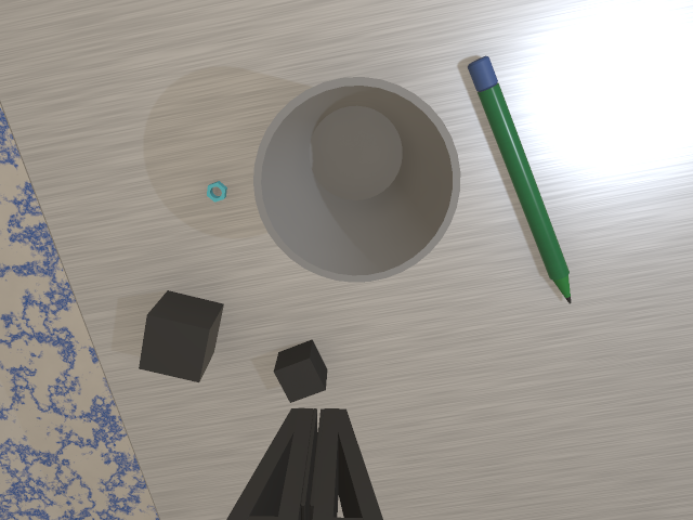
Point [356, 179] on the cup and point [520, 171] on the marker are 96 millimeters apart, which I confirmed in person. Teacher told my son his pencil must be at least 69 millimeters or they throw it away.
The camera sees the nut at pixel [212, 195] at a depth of 331 millimeters.
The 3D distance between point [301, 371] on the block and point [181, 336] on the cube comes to 78 millimeters.
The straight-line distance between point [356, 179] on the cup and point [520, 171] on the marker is 96 millimeters.
